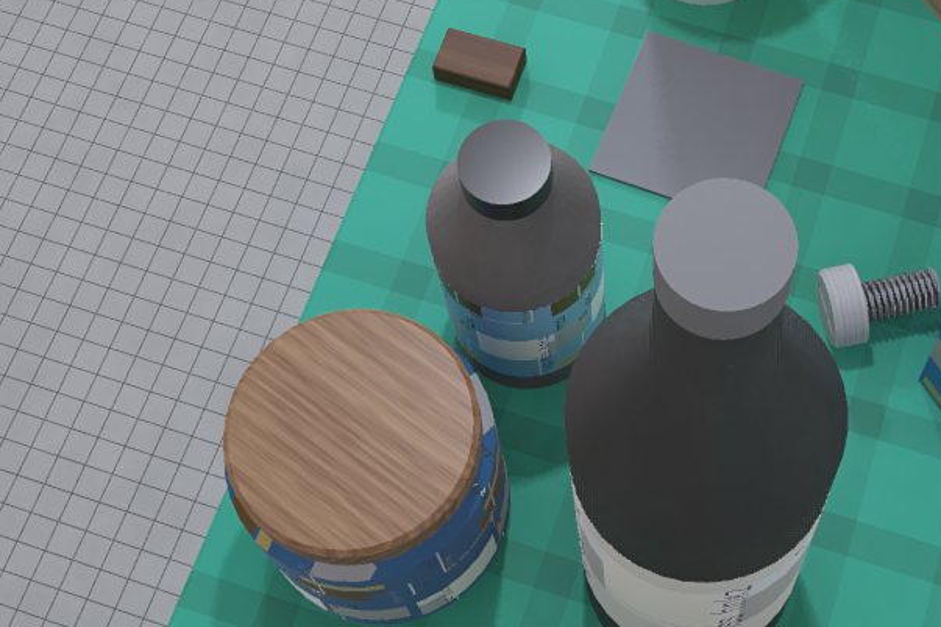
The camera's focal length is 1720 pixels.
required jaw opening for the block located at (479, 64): 0.9 in.
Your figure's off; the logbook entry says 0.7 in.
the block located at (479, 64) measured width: 0.7 in.
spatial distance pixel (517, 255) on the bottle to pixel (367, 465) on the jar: 2.5 in.
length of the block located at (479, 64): 1.1 in.
